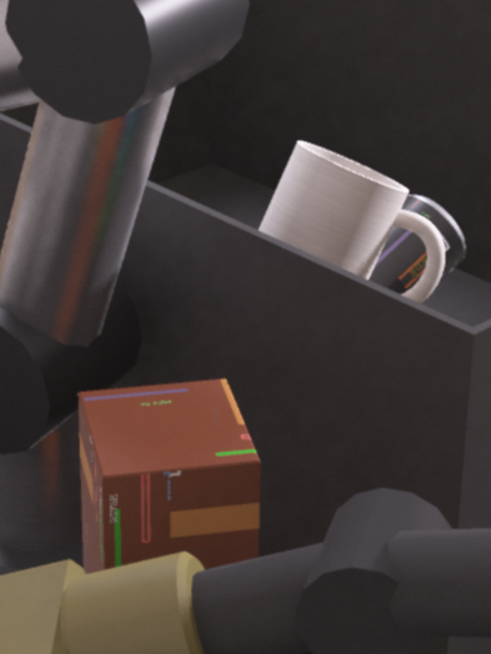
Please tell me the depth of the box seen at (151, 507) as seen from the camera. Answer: Approx. 83.4 cm
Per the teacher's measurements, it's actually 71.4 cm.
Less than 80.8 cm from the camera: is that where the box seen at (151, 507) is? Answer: Yep
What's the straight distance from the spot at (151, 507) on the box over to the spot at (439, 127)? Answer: Approx. 55.2 cm
